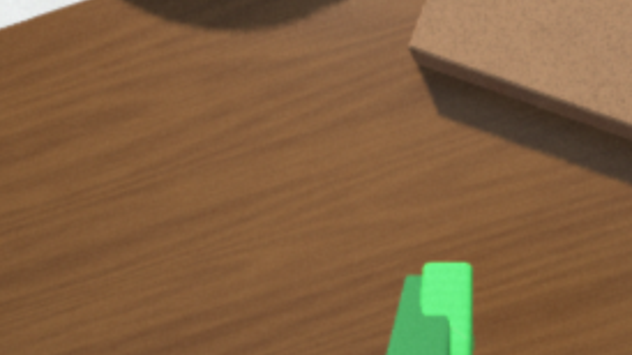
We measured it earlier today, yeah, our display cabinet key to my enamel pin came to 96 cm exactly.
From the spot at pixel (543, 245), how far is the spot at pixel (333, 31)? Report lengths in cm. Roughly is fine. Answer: Around 9 cm
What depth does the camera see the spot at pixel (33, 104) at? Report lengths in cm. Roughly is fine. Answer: Around 26 cm
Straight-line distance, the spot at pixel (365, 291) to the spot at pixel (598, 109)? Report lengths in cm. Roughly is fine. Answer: Around 9 cm
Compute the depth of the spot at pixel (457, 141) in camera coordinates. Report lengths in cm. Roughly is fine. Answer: Around 23 cm
